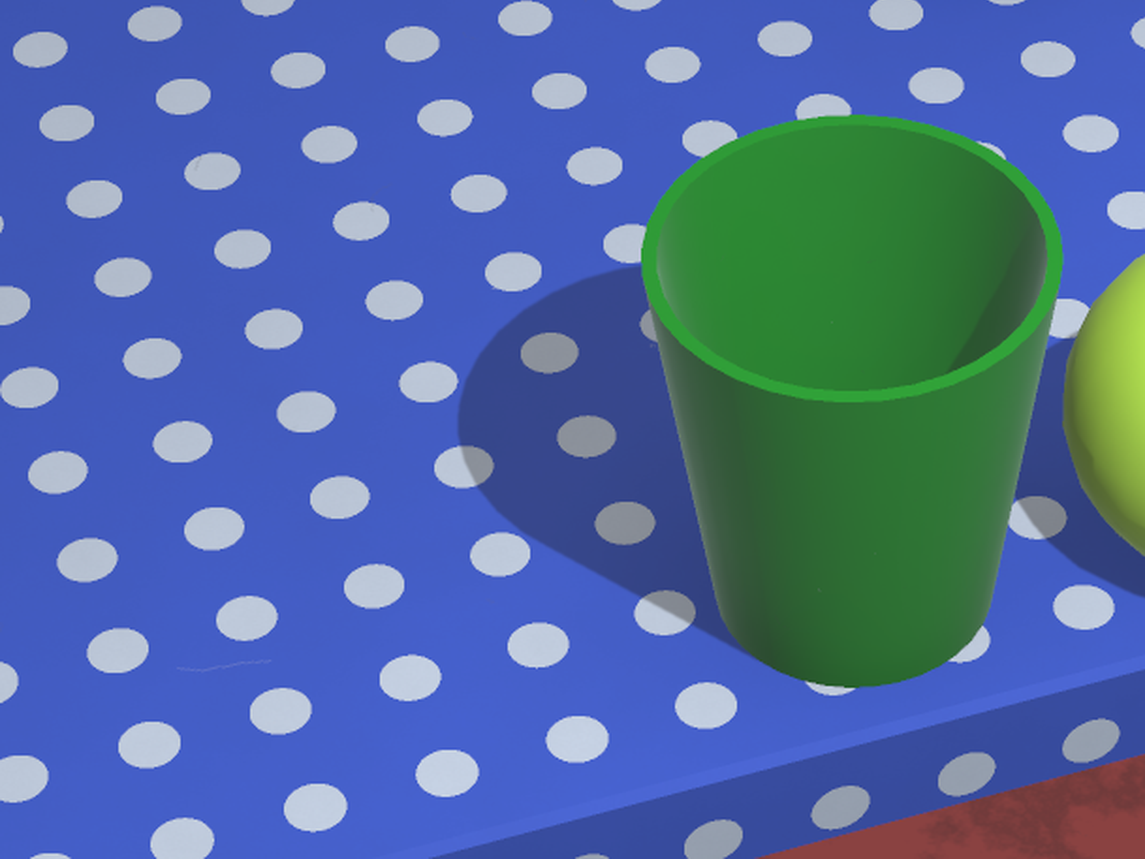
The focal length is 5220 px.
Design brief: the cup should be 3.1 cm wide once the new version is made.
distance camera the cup 105.9 cm
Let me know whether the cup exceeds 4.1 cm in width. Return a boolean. True
